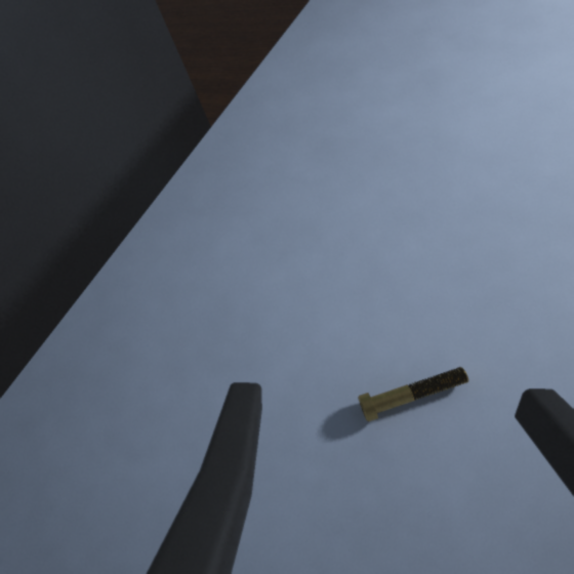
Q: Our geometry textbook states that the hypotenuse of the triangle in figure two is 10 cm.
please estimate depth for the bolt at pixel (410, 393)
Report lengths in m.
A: ~0.164 m
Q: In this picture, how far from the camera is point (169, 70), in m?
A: ~0.617 m
